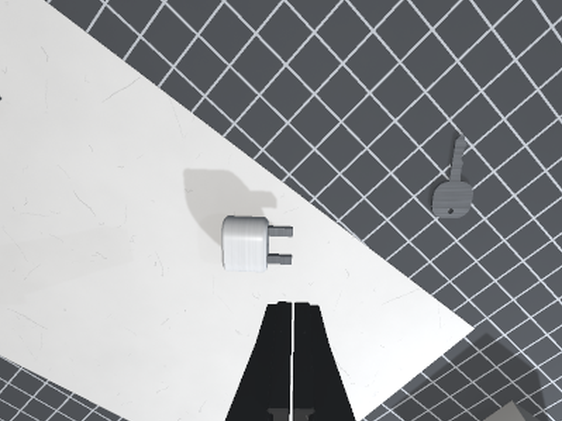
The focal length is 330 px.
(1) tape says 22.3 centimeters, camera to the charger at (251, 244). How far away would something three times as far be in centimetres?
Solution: Going by the figure you gave, it's 66.9 centimeters.
